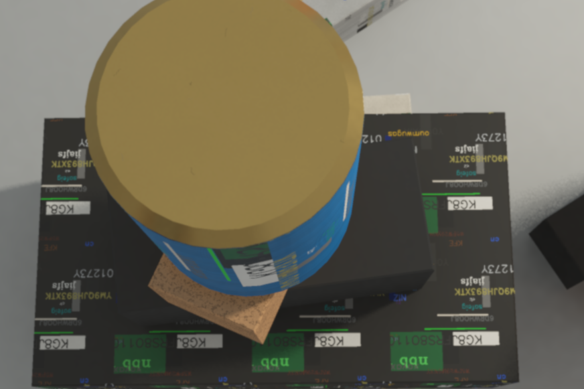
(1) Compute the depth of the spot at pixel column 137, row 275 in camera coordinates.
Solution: Approximately 0.425 m
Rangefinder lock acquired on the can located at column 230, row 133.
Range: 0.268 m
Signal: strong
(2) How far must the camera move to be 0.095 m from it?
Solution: 0.173 m
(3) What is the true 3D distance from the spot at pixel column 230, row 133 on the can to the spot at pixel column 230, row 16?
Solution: Approximately 0.032 m
